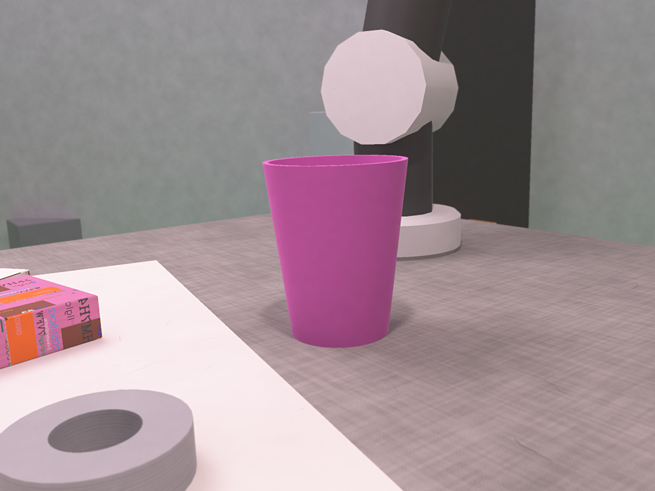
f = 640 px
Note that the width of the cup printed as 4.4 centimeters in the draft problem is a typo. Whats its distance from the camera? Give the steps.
Real span ~ 6.6 cm
Endpoints: (278, 253), (397, 249)
Apparent span = sqrt((397 - 278)**2 + (253 - 249)**2) = 119 px
Depth = focal length * real span / apparent span = 640 * 6.6 / 119 = 35.5 cm
